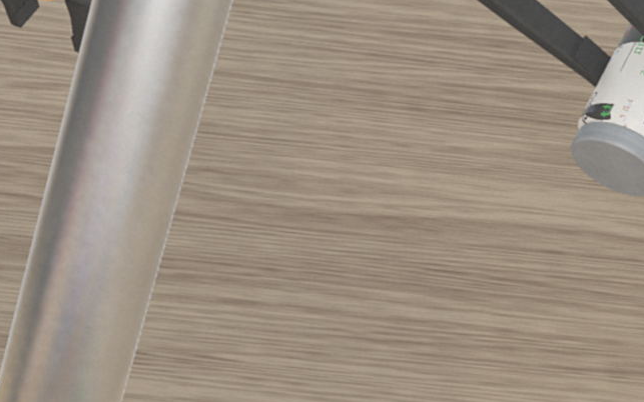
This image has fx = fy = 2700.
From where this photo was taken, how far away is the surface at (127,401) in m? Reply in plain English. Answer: Maybe 3.23 m.
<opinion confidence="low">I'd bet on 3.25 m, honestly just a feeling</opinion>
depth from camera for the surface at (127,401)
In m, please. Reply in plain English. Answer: About 3.23 m from the camera.
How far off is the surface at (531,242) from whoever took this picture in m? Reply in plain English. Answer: It's roughly 3.65 m from the lens.
